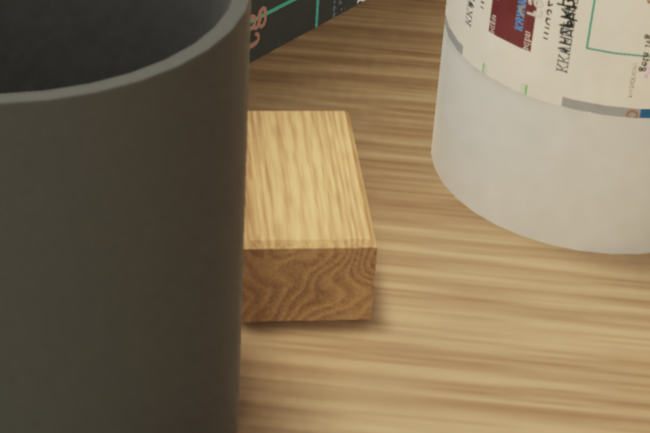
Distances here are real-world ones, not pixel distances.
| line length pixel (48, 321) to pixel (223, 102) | 4.9cm |
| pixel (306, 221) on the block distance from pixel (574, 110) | 7.2cm |
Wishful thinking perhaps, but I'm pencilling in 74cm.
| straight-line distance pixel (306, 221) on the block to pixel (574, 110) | 7.2cm |
